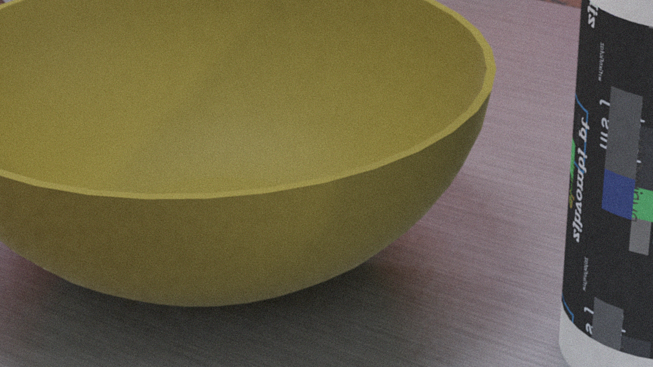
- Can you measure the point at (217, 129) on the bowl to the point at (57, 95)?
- 6 cm
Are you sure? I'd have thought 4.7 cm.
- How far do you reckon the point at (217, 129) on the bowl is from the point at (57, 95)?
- 6 cm
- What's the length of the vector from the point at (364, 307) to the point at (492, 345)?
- 4.4 cm
